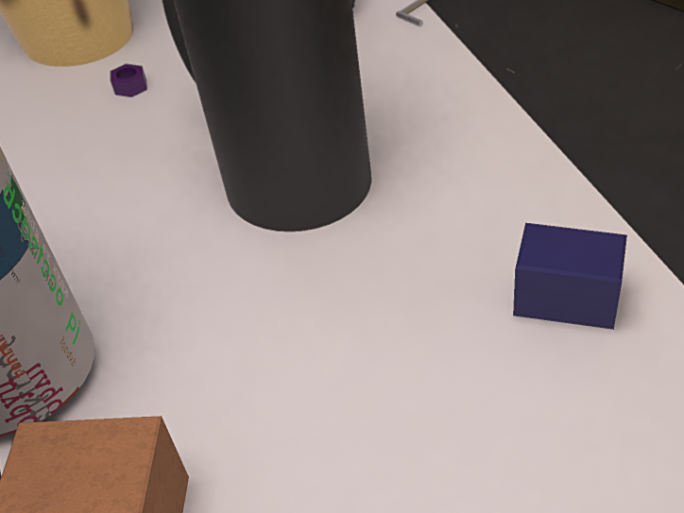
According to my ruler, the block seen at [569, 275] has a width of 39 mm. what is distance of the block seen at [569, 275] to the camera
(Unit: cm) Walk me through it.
True span ≈ 3.9 cm (given)
Edge pixels: (515, 267), (621, 282)
Span in the image = √((621 - 515)² + (282 - 267)²) = 107 px
Focal length ≈ 900 px
Distance from the camera = focal length × true span / span in the image = 900 × 3.9 / 107 = 32.8 cm
